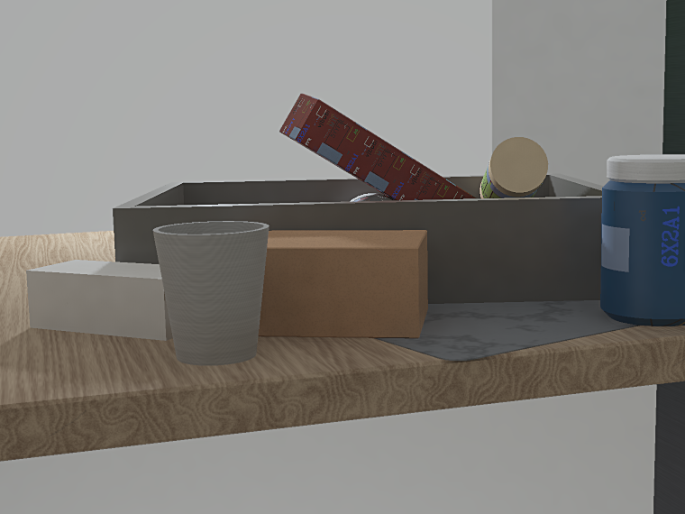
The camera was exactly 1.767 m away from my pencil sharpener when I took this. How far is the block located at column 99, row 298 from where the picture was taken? 0.645 m
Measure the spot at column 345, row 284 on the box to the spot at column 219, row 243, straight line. 0.103 m
